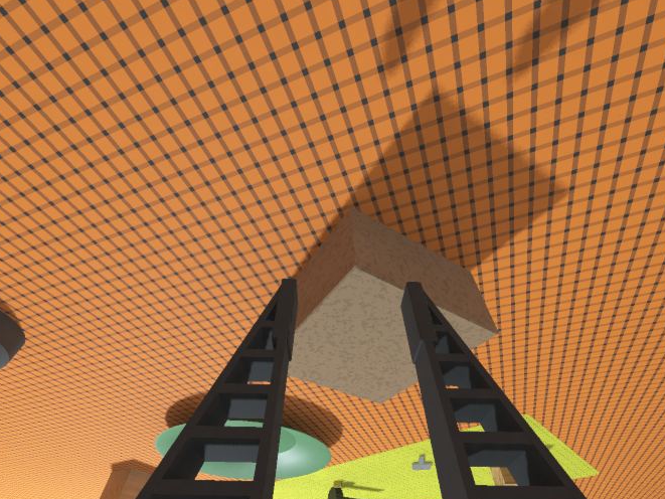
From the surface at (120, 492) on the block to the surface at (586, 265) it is 642 mm.
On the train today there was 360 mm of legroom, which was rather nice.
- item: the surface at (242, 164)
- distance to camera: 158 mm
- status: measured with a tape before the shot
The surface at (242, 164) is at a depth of 158 mm.
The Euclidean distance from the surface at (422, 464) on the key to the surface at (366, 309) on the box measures 418 mm.
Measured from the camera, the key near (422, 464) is 451 mm away.
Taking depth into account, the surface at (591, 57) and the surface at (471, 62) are 47 mm apart.
